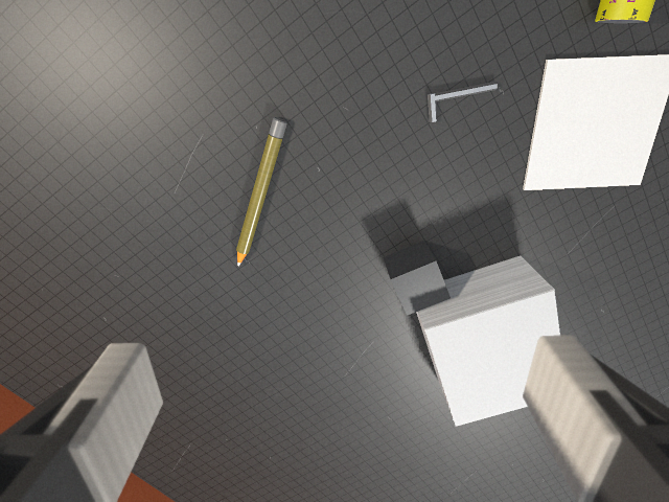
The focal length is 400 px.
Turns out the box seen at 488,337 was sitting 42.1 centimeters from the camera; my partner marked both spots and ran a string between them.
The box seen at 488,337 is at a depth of 42.1 centimeters.
